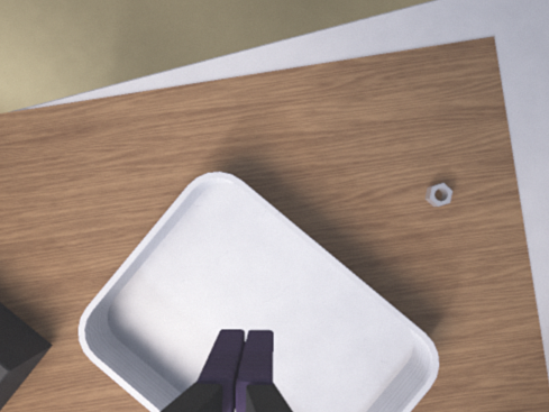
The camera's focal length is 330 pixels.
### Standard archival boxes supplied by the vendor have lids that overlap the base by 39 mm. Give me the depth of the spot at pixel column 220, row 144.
269 mm

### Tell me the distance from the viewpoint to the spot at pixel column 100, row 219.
269 mm

